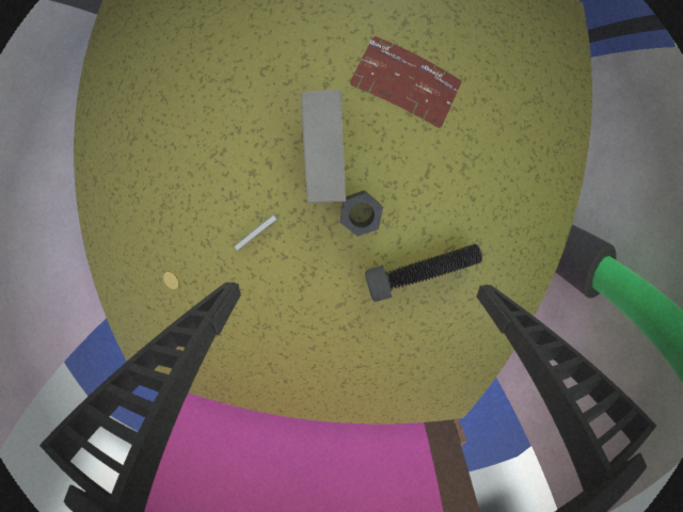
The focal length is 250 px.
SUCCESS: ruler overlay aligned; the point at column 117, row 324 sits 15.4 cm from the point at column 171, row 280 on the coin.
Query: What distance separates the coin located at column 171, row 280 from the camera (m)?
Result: In camera coordinates, the coin located at column 171, row 280 has a depth of 0.185 m.
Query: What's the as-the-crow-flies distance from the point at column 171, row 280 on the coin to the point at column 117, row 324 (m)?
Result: A straight line from the point at column 171, row 280 on the coin to the point at column 117, row 324 would be 0.154 m long.
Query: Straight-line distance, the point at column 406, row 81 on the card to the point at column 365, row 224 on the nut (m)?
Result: The segment joining the point at column 406, row 81 on the card and the point at column 365, row 224 on the nut has a length of 0.1 m.
